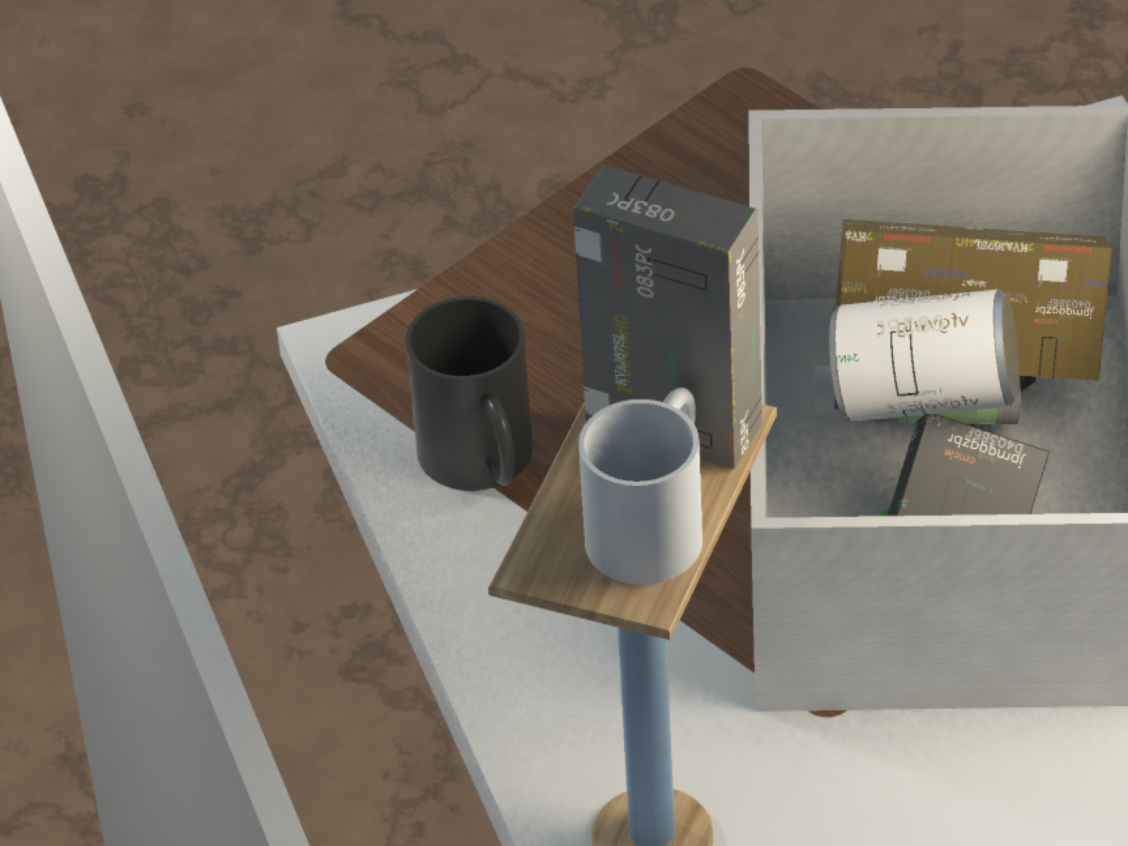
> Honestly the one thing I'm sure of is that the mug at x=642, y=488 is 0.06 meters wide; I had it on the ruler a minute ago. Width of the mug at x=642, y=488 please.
0.06 meters
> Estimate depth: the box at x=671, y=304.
approximately 2.31 meters
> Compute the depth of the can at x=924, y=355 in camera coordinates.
approximately 2.6 meters
